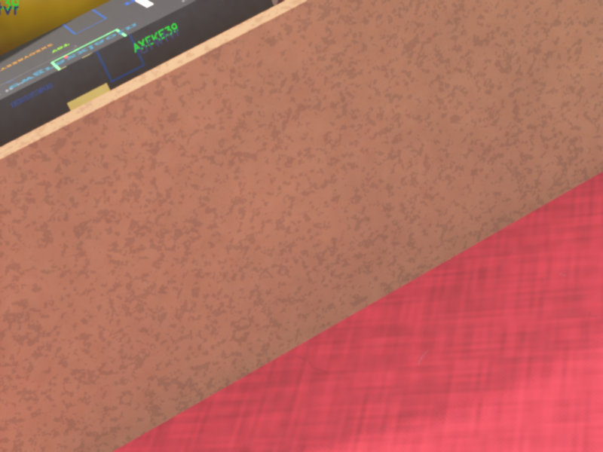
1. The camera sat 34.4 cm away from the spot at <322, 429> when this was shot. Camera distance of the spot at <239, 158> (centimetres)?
33.5 centimeters
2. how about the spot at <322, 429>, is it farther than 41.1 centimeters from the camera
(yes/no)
no
